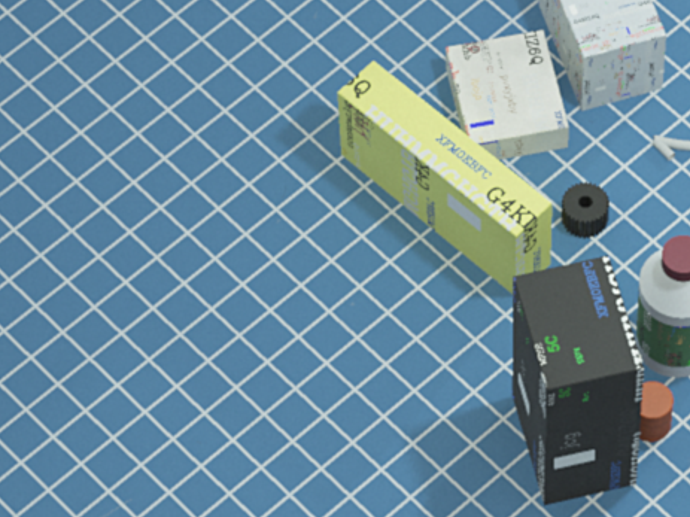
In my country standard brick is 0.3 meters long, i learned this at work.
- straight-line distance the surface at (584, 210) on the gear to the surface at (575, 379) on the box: 0.3 meters.
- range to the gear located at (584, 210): 2.8 meters.
